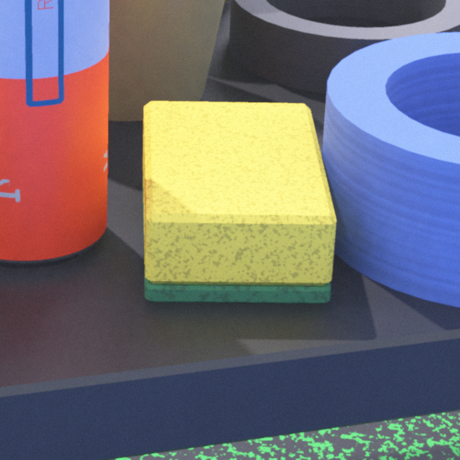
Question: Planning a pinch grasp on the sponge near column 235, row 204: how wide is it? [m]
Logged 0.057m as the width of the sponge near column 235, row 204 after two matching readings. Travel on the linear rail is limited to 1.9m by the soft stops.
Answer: 0.057m

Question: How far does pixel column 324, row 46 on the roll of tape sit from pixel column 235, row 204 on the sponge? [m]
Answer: 0.163m

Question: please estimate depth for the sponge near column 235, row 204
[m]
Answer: 0.52m

